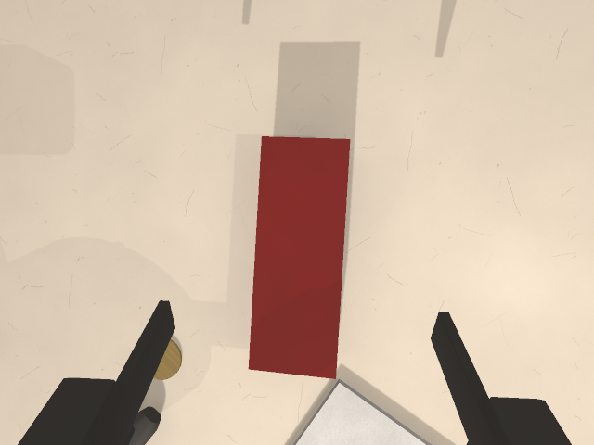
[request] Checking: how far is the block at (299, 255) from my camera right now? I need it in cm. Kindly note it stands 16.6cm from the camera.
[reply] 16.6cm
